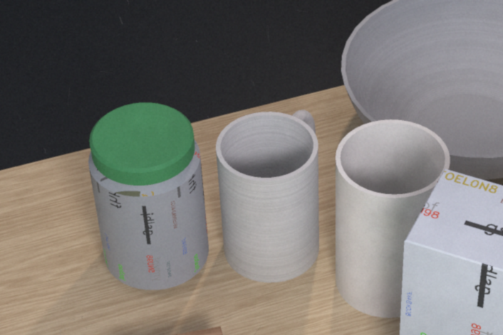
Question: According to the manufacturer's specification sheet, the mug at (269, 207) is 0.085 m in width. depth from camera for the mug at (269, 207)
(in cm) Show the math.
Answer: Actual size = 8.5 cm (your figure)
Opposite edges: (220, 198), (318, 195)
Size in pixels = sqrt((318 - 220)**2 + (198 - 195)**2) = 98 px
Focal length ~ 1480 px
Depth = focal length * actual size / size in pixels = 1480 * 8.5 / 98 = 128.4 cm
